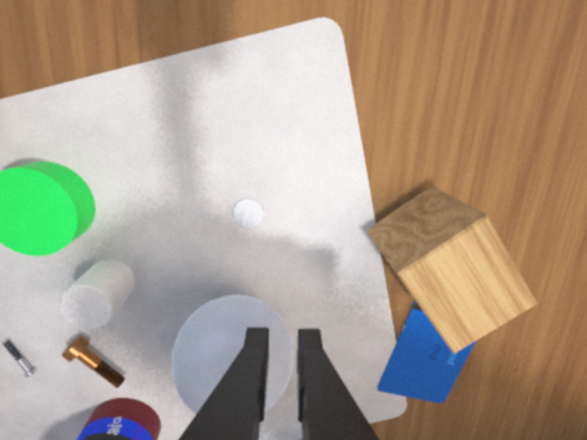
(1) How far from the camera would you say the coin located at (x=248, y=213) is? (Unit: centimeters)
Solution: ~20 cm
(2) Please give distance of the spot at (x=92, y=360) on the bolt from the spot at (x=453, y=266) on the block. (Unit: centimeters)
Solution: ~22 cm
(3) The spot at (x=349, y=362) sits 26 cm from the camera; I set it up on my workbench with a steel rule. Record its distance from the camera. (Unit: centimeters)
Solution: 26 cm
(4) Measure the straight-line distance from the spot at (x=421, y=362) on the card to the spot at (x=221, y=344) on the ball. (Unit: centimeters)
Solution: ~16 cm
